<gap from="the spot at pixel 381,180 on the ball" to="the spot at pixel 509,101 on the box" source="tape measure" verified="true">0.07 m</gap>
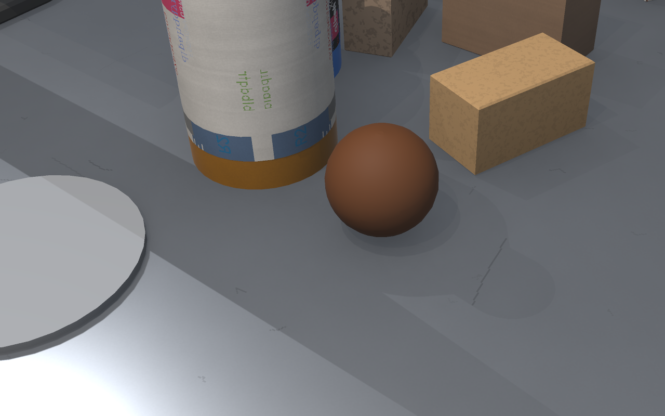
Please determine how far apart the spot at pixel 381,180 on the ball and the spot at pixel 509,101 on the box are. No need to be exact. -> Based on your figure, 0.07 m.
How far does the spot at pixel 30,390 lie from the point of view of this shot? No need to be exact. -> Depth: 0.27 m.
